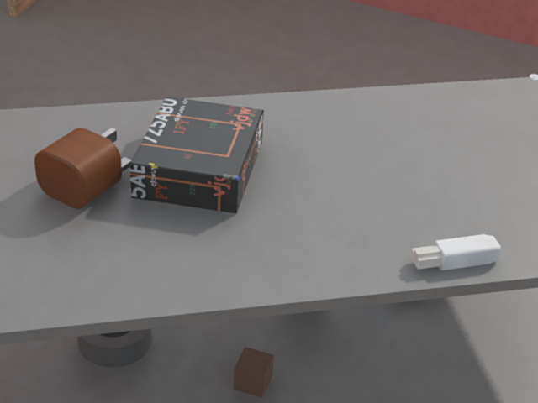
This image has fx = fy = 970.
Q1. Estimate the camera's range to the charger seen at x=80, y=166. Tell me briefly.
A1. Close to 593mm.

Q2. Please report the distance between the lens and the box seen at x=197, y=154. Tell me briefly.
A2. Somewhere near 619mm.

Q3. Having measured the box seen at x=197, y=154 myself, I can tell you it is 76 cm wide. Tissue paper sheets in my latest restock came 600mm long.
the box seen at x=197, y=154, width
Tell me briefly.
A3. That 76 cm doesn't fit this picture. I'd estimate 76mm.

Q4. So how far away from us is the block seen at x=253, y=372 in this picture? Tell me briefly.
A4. That's 657mm.

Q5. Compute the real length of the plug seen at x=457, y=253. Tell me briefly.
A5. Around 54mm, longest side.

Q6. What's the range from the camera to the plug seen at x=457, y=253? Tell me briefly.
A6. About 575mm from the camera.

